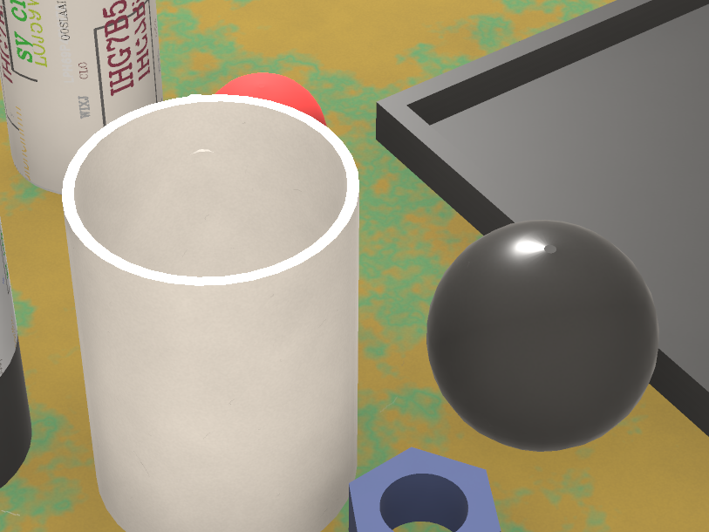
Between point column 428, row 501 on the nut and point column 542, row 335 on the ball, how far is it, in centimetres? approx. 5.9 centimeters
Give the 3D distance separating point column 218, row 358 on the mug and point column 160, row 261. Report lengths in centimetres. approx. 7.6 centimeters
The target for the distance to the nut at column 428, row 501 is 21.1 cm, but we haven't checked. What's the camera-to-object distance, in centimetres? approx. 55.5 centimeters
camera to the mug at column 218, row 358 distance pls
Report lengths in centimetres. approx. 49.5 centimeters
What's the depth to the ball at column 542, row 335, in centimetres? approx. 53.7 centimeters
